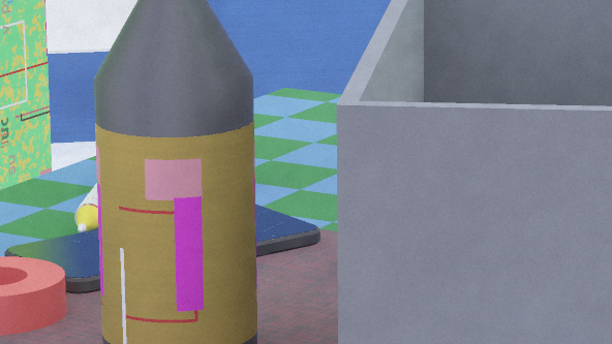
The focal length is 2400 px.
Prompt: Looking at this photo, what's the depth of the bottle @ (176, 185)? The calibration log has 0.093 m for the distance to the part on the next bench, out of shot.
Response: 1.036 m.

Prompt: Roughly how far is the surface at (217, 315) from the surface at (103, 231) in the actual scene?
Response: 0.062 m.

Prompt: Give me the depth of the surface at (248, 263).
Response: 1.065 m.

